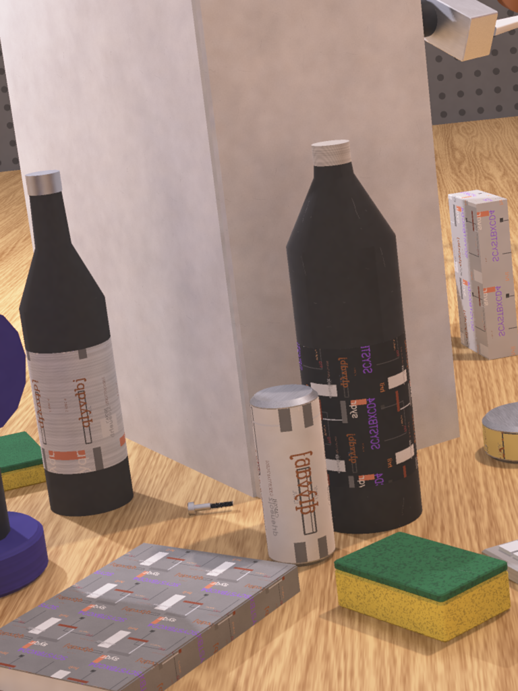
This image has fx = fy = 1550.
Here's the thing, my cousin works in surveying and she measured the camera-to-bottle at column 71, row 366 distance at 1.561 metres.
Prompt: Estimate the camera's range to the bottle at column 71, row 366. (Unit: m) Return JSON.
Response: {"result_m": 1.561}

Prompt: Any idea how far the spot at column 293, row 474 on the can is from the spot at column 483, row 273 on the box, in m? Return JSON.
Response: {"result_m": 0.682}

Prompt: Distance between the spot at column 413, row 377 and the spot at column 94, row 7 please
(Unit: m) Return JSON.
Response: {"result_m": 0.524}

